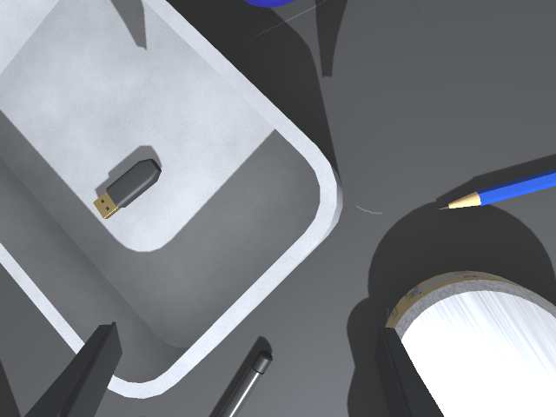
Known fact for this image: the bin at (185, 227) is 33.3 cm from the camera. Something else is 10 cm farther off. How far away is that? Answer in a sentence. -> That would be 43.3 cm.
